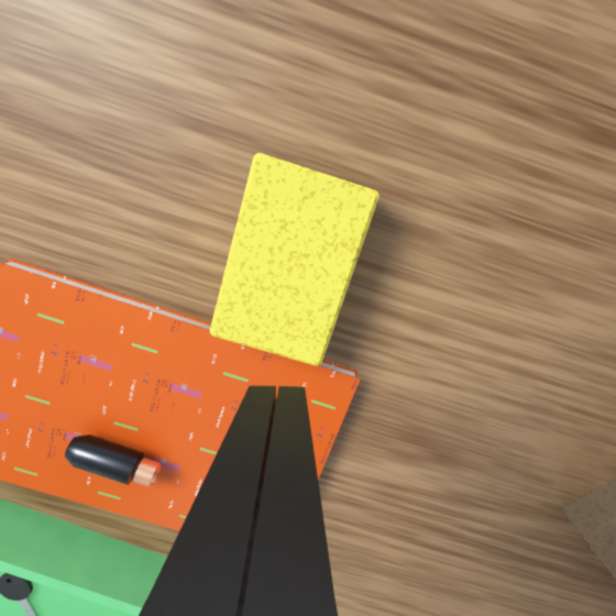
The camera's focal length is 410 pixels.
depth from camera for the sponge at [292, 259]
Maybe 20 centimetres.
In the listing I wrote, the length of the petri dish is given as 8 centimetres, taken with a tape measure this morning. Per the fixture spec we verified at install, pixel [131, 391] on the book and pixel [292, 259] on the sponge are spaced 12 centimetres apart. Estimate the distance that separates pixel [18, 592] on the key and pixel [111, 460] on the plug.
I get 15 centimetres.
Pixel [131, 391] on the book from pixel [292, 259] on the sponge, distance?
It's 12 centimetres, as stated.
